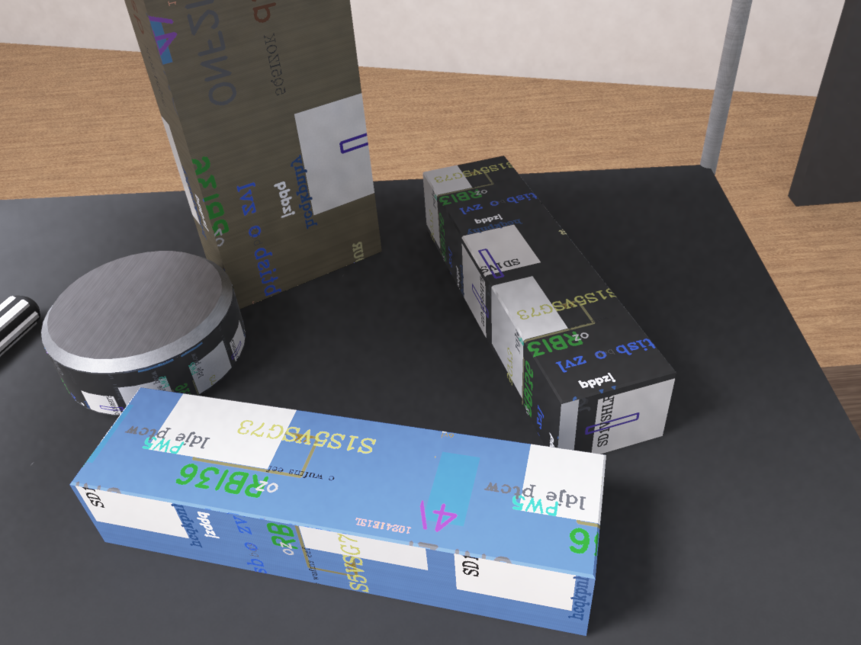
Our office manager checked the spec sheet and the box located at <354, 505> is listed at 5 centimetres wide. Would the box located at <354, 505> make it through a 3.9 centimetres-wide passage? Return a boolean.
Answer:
false
